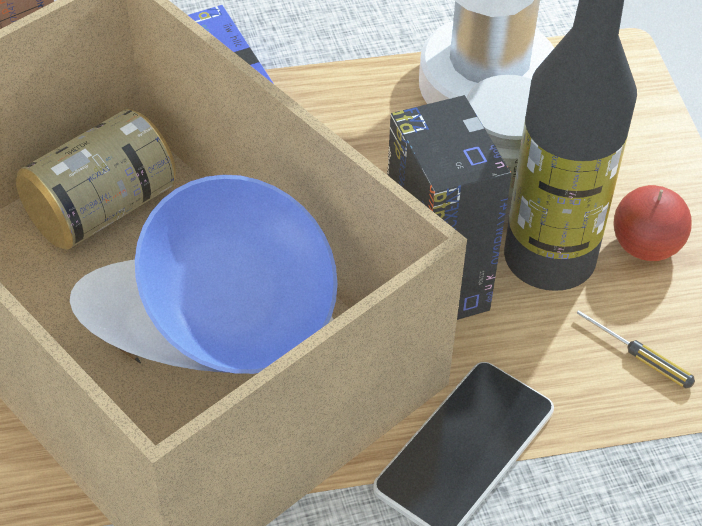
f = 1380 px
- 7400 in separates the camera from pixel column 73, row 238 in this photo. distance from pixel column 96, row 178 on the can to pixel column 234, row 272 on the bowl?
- About 6.6 in.
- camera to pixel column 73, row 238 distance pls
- I think there's been a mix-up: it looks like 42.8 in, not 7400 in.
